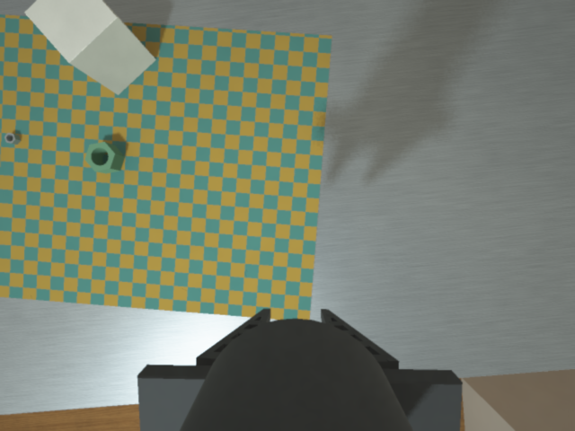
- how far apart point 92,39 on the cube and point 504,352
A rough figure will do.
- My estimate is 46 centimeters.
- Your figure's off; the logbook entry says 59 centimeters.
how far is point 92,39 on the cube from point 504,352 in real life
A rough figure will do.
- It comes to 59 centimeters.
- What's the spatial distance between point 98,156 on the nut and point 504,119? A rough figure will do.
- It comes to 51 centimeters.
